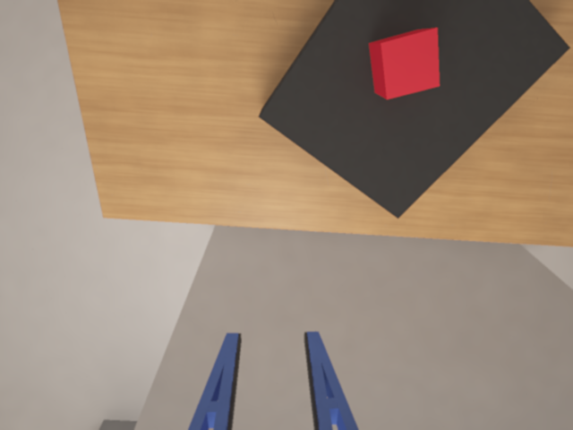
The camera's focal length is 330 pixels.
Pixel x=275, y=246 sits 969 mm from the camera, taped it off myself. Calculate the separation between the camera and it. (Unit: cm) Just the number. 96.9
